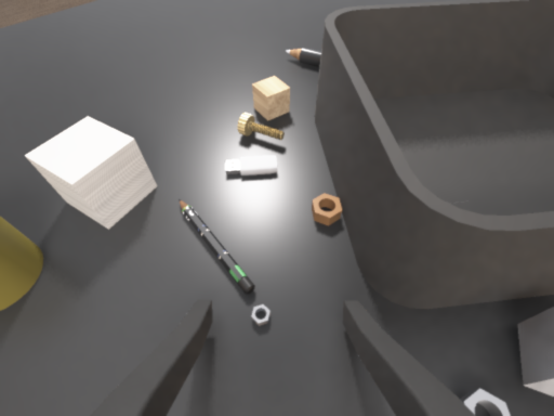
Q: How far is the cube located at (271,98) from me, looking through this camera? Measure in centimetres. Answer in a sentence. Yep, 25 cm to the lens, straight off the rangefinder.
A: The scene depth at the cube located at (271,98) is 25 cm.
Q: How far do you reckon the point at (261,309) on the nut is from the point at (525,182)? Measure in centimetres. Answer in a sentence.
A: The distance from the point at (261,309) on the nut to the point at (525,182) is 20.6 cm.
